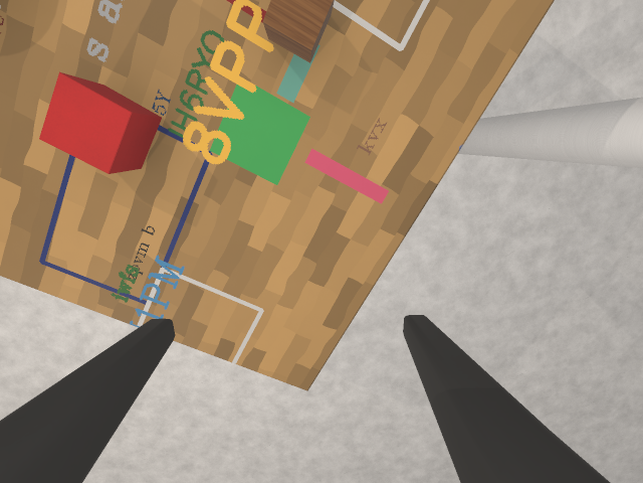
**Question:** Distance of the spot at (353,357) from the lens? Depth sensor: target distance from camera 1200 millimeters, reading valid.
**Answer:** Using the given value, 1200 millimeters.

